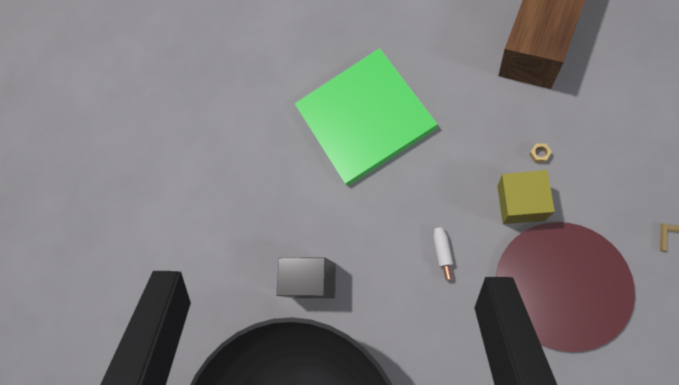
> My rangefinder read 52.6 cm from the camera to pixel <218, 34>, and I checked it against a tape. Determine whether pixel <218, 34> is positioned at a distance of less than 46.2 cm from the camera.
no
